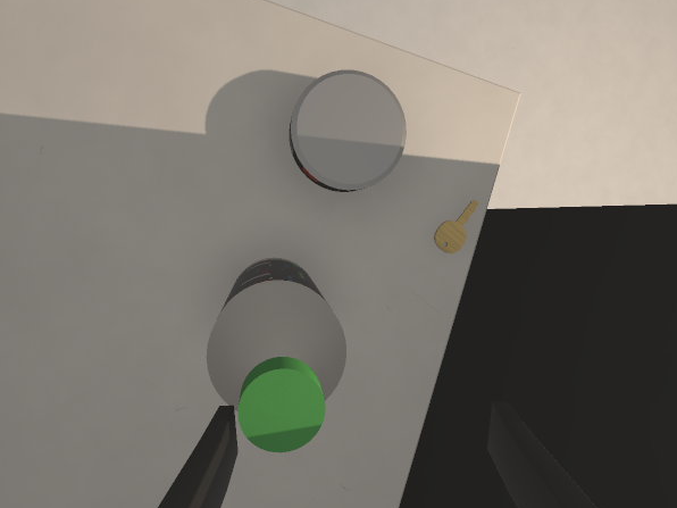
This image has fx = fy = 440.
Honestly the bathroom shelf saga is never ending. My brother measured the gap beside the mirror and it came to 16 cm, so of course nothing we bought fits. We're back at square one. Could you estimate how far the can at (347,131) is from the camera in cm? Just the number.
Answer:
31.1
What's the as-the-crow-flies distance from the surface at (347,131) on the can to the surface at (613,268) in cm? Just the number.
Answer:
57.1
